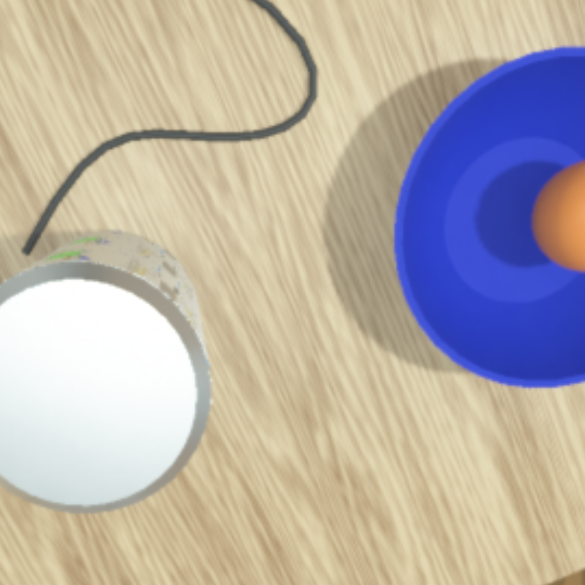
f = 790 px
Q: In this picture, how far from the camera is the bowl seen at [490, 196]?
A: 0.321 m
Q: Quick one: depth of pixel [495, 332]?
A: 0.319 m
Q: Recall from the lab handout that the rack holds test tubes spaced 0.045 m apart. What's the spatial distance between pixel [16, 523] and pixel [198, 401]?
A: 0.167 m
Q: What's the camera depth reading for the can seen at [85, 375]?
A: 0.19 m
